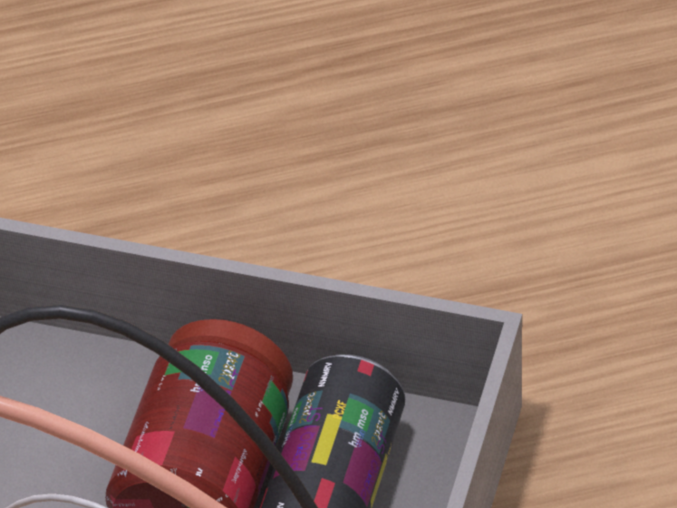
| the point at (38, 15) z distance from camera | 8.6 ft |
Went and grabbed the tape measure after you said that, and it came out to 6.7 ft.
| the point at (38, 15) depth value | 6.7 ft |
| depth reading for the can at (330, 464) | 6 ft |
